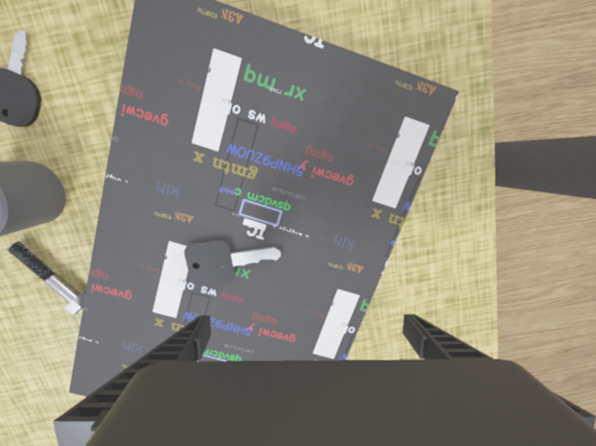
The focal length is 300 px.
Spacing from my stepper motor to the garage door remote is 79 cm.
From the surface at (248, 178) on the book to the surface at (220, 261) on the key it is 5 cm.
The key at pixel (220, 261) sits 16 cm from the camera.
